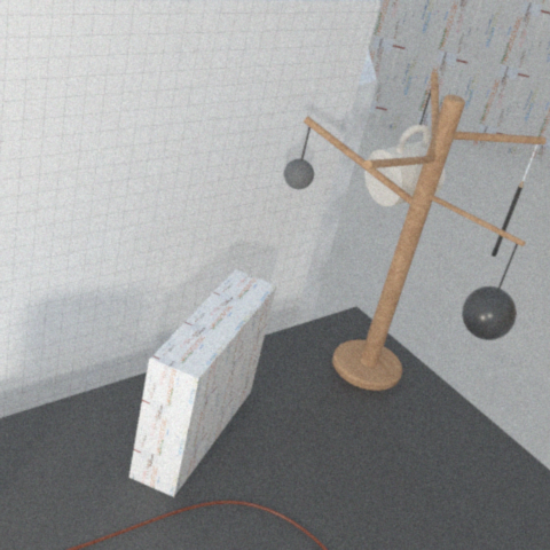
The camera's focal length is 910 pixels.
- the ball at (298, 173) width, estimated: 3.7 cm.
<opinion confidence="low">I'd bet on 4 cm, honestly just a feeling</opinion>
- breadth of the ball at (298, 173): 3.7 cm.
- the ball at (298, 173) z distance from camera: 116.1 cm.
